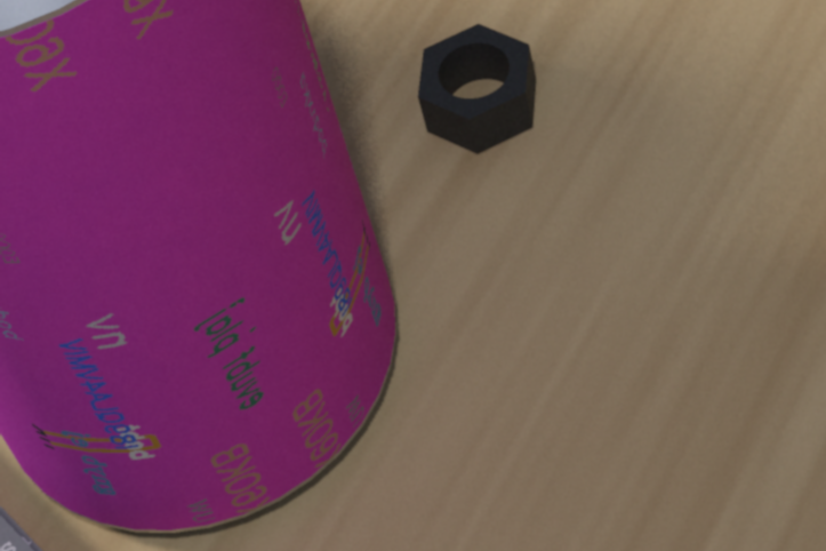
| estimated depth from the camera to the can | 0.252 metres. |
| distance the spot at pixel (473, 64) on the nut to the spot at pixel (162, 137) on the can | 0.121 metres. |
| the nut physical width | 0.021 metres. |
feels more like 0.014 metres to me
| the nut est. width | 0.021 metres. |
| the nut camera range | 0.368 metres. |
